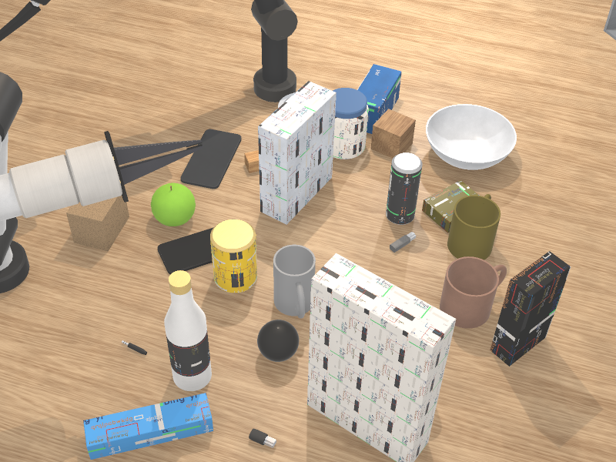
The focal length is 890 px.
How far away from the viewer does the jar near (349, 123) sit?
The depth at the jar near (349, 123) is 1.66 m.
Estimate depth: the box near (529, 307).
In camera coordinates, the box near (529, 307) has a depth of 1.3 m.
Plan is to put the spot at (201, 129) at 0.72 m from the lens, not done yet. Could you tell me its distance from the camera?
The distance from the camera to the spot at (201, 129) is 1.79 m.
